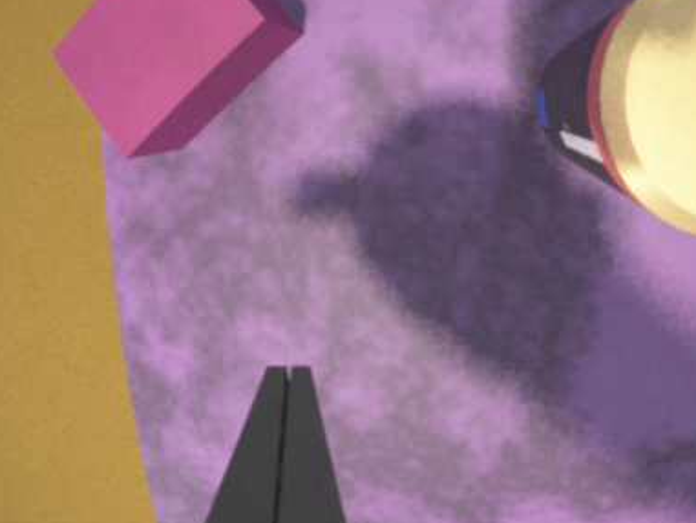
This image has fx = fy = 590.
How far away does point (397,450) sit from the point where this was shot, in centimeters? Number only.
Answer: 27.6
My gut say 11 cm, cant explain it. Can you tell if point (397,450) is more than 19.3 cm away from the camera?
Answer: yes
